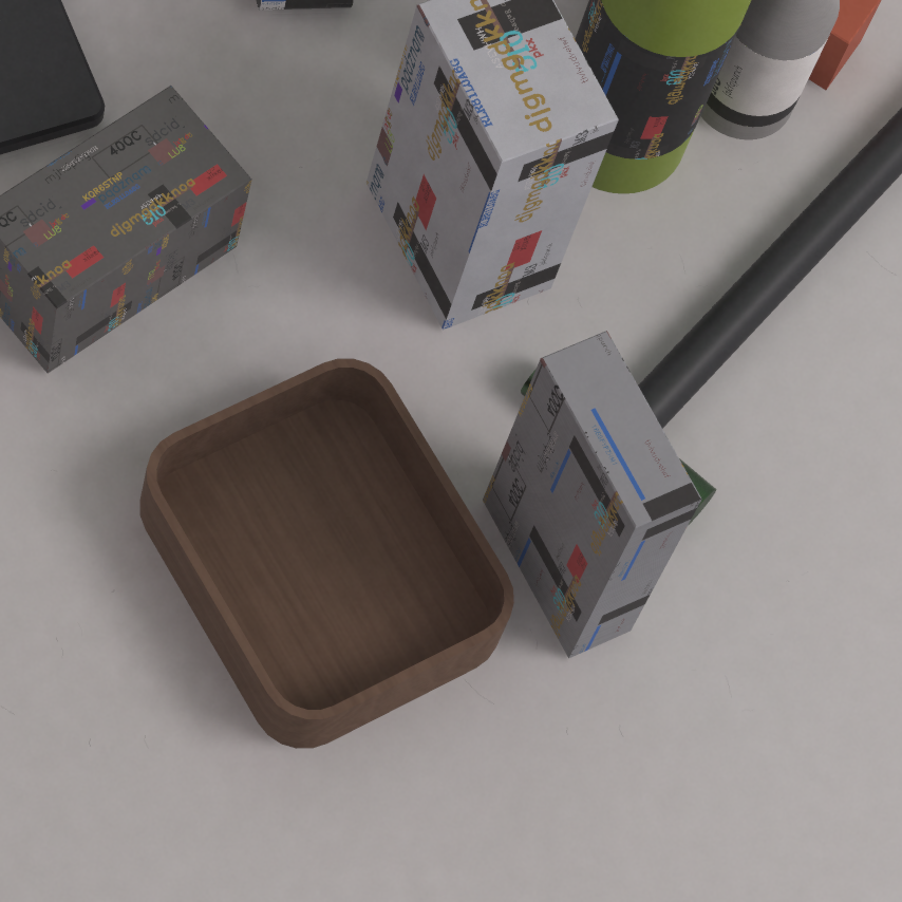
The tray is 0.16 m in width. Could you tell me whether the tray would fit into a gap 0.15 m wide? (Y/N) N
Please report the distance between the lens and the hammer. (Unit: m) 2.31
